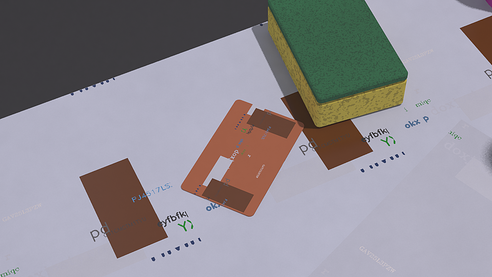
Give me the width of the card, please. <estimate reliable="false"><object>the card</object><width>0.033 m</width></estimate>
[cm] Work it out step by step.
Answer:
Distance ≈ 64.1 cm
Opposite edges: (211, 138), (276, 175)
Size in the image = √((276 - 211)² + (175 - 138)²) = 75 px
Focal length ≈ 940 px
Physical size = distance · size in the image / focal length = 64.1 · 75 / 940 = 5.1 cm
